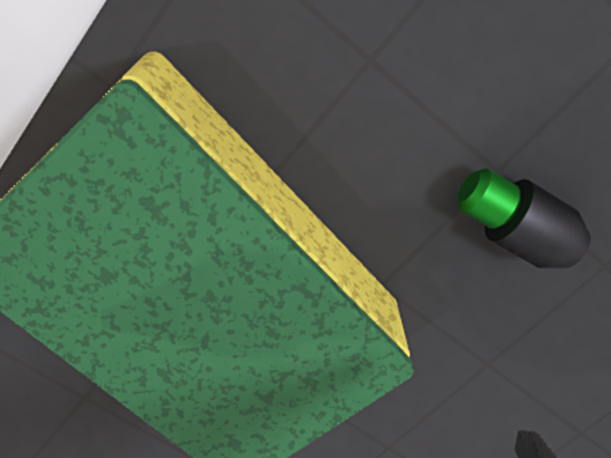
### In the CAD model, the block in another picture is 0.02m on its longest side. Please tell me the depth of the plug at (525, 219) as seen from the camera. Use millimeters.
176

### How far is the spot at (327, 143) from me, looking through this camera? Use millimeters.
186

